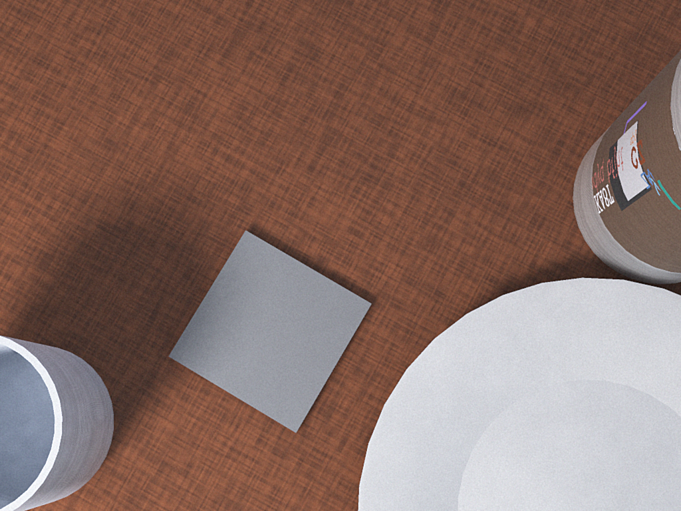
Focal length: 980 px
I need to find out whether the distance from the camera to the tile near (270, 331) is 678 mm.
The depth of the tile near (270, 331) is 494 mm.
